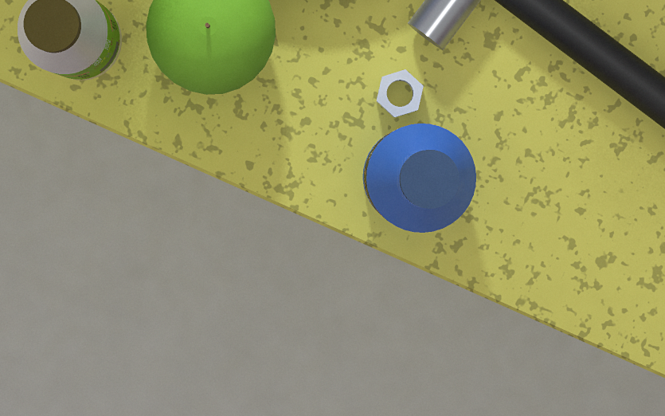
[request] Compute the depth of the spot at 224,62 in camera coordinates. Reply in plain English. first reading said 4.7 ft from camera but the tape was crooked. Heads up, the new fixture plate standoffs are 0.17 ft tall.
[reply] The spot at 224,62 sits about 4.2 ft away.
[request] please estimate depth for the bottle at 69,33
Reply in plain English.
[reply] Maybe 4 ft.
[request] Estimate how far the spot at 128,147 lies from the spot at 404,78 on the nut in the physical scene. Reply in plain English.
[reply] Around 2.3 ft, point to point.
